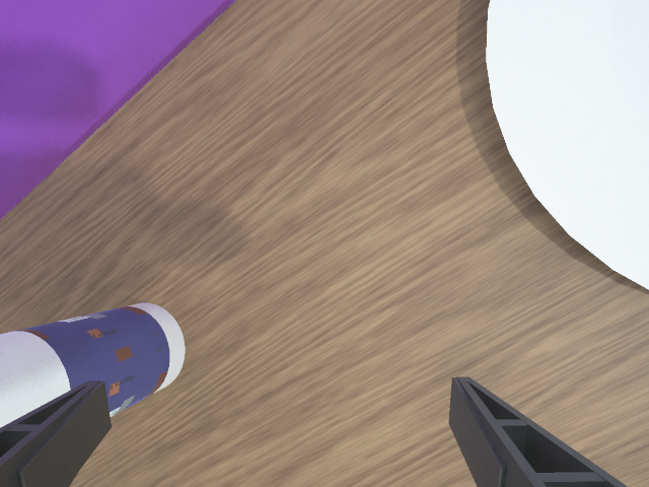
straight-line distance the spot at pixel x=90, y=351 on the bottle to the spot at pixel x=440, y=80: 221 millimeters
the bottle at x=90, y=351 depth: 193 millimeters
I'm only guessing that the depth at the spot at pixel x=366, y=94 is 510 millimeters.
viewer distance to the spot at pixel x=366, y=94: 222 millimeters
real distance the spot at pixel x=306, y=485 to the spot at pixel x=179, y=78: 258 millimeters
